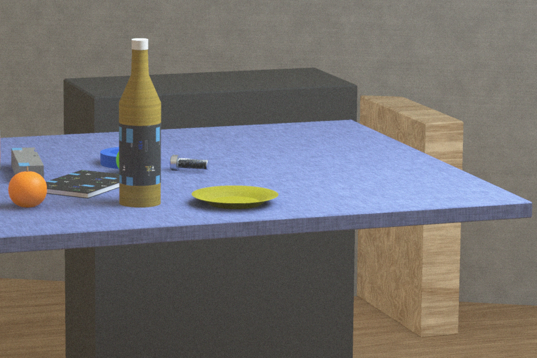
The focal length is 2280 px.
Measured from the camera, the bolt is 14.6 ft away.
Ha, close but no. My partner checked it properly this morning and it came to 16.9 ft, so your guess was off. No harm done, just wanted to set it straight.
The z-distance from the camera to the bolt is 16.9 ft.
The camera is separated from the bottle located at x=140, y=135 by 15.6 ft.
